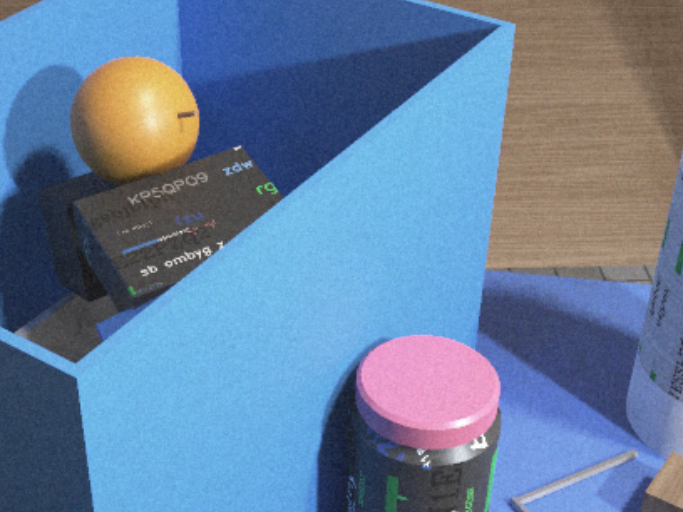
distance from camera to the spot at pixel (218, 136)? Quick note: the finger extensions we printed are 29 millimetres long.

Approximately 710 millimetres

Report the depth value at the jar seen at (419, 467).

Approximately 519 millimetres

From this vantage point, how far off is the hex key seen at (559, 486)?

Approximately 638 millimetres

